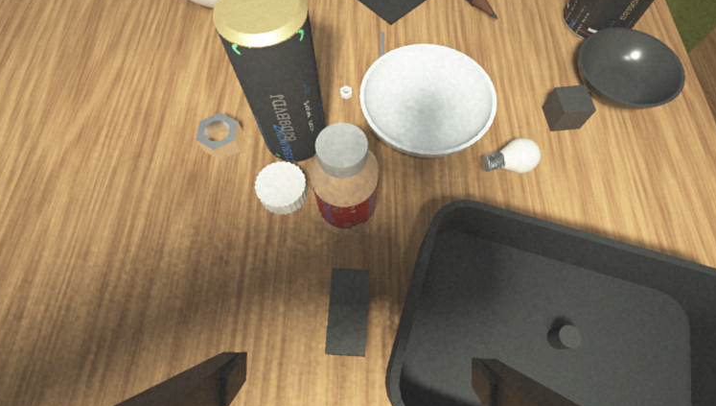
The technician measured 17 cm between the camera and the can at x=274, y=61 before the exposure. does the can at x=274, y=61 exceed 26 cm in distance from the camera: No.
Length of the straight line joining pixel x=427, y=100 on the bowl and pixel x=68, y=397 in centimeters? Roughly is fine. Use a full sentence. The vector from pixel x=427, y=100 on the bowl to pixel x=68, y=397 has a length of 27 cm.
